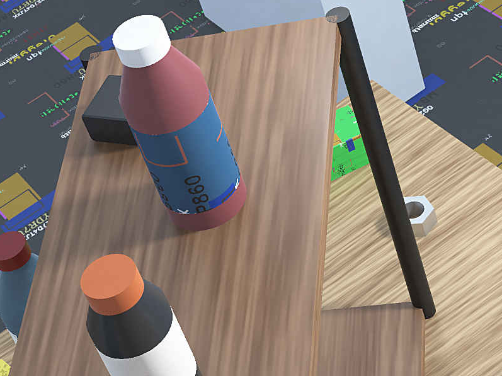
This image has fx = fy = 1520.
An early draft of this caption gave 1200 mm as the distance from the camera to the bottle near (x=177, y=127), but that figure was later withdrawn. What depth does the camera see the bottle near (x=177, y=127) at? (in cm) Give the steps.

True span: about 4.9 cm
Opposite edges: (135, 139), (214, 105)
Span in pixels = sqrt((214 - 135)^2 + (139 - 105)^2) = 86 px
Distance from the camera = focal length * true span / span in pixels = 1520 * 4.9 / 86 = 86.6 cm
